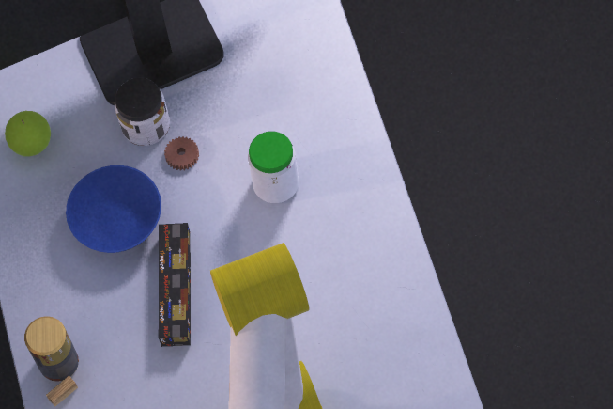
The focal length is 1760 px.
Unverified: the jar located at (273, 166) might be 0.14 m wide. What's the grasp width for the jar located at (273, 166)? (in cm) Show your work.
Depth ≈ 282.4 cm
Edges: (250, 171), (296, 163)
Apparent span = √((296 − 250)² + (171 − 163)²) = 47 px
Actual span = depth × apparent span / focal length = 282.4 × 47 / 1760 = 7.5 cm
